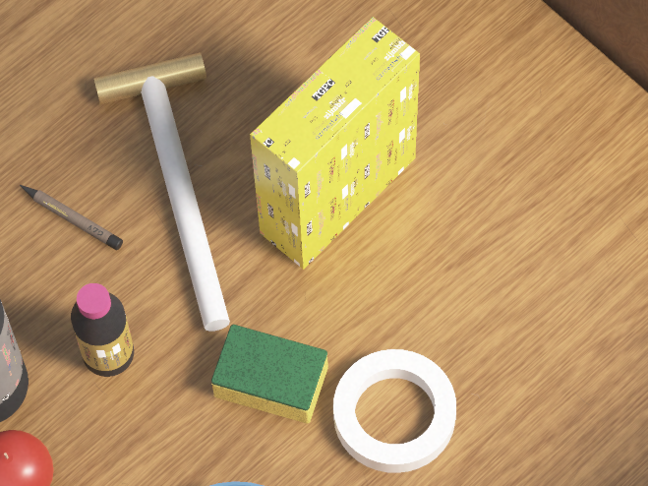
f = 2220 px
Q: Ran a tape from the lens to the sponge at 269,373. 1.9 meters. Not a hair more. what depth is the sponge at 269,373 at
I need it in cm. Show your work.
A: Depth = 190.0 cm (your figure)
No estimate is needed, so the answer is 190.0 cm.
